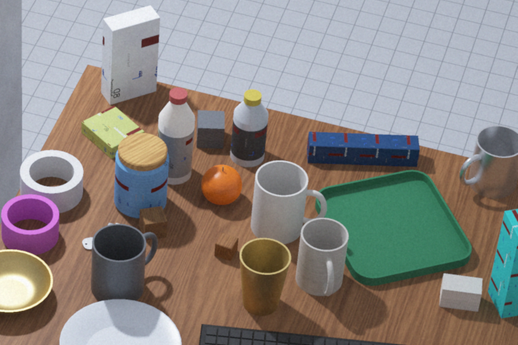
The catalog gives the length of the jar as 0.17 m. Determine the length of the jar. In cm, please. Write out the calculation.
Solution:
Real span ≈ 17.0 cm (as stated)
So the length is 17.0 cm.
